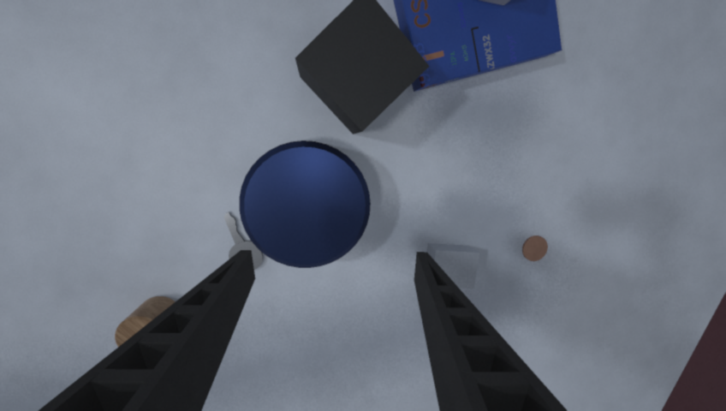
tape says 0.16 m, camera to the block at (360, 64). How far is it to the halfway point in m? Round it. 0.08
